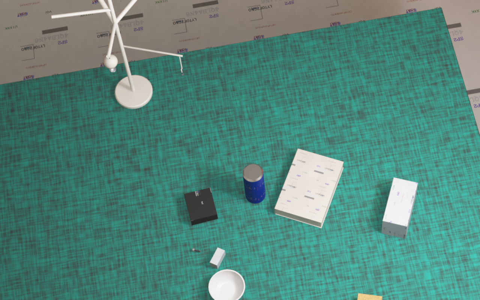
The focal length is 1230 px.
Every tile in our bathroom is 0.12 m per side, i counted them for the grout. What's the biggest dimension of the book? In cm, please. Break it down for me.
Depth ≈ 320.3 cm
Opposite edges: (297, 220), (321, 155)
Size in pixels = √((321 - 297)² + (220 - 155)²) = 69 px
Real size = depth × size in pixels / focal length = 320.3 × 69 / 1230 = 18.0 cm
